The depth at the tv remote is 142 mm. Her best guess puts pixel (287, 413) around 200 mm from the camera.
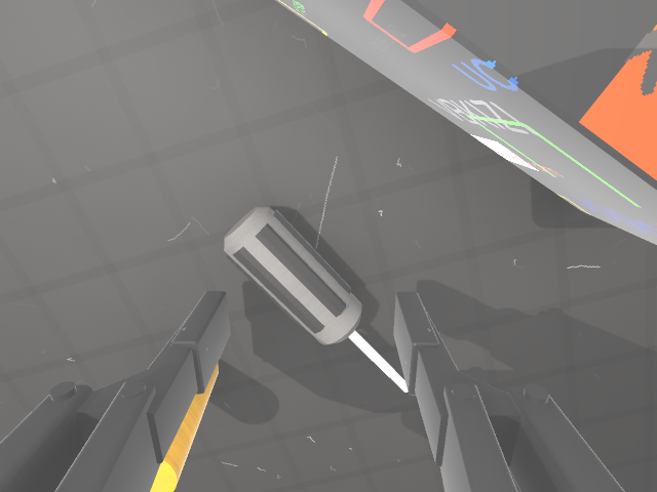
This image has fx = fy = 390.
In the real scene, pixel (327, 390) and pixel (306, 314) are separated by 56 mm, point to point.
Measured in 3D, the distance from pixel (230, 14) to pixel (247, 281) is 88 mm.
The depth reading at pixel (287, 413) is 171 mm.
